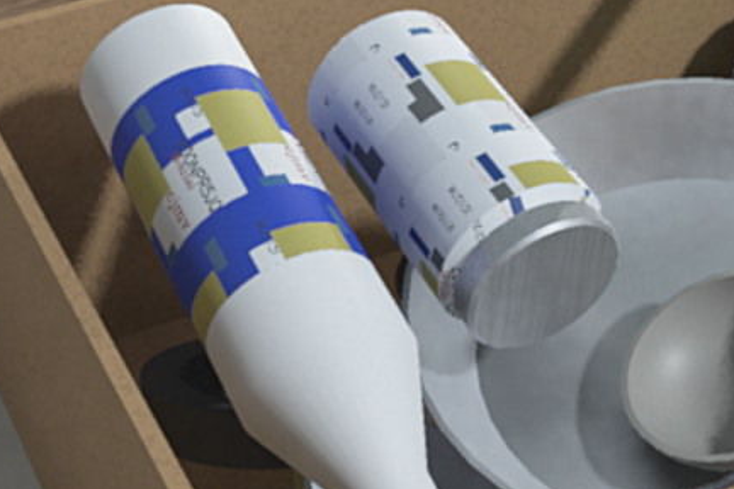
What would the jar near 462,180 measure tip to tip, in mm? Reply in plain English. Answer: It's 157 mm long.
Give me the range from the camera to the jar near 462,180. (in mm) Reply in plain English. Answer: Its depth is about 709 mm.
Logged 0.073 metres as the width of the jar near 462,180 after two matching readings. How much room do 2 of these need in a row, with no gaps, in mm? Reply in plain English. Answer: It works out to 146 mm.
